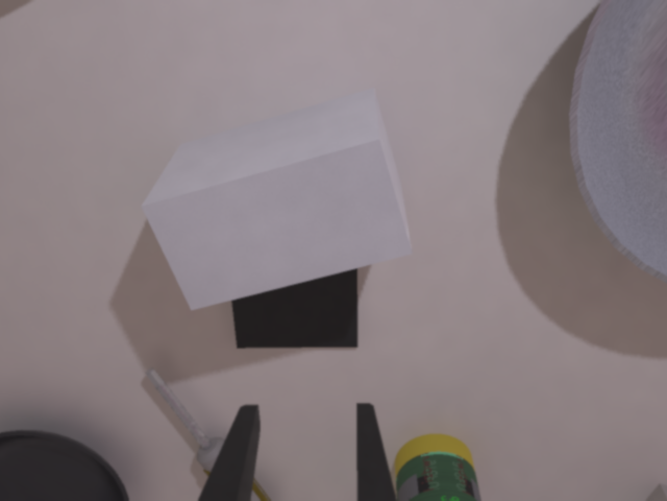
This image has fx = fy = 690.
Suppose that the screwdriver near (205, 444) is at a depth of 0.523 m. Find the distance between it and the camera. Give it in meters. 0.523 m
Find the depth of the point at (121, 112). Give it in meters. 0.419 m
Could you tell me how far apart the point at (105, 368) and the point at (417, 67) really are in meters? 0.31 m
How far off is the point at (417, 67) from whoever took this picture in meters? 0.402 m
